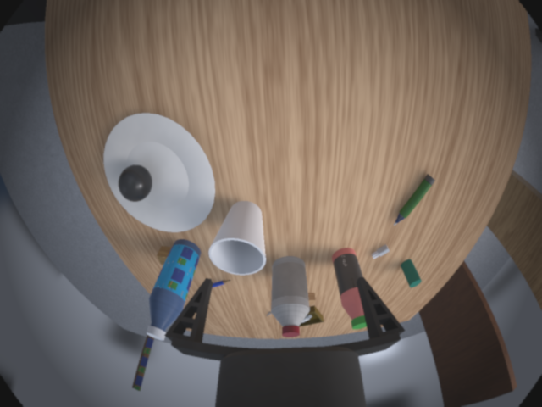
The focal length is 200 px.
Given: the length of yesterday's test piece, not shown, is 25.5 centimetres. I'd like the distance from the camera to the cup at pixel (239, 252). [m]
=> 0.292 m
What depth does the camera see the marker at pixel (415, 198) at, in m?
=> 0.276 m
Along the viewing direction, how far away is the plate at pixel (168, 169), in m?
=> 0.272 m
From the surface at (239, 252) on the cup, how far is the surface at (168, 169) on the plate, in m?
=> 0.166 m
